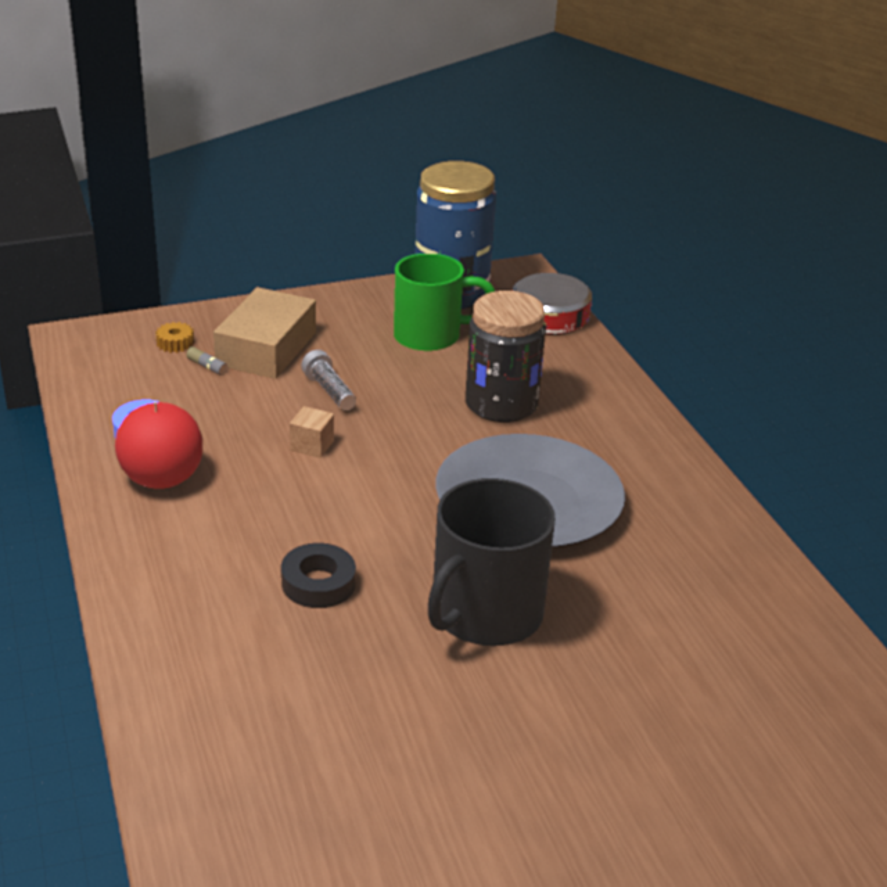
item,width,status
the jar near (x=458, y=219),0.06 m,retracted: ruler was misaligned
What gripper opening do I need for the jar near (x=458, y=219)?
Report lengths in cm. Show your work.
Distance from the camera ≈ 148.2 cm
Endpoints: (415, 217), (494, 223)
Size in pixels = √((494 − 415)² + (223 − 217)²) = 79 px
Focal length ≈ 1370 px
Actual size = distance from the camera × size in pixels / focal length = 148.2 × 79 / 1370 = 8.5 cm
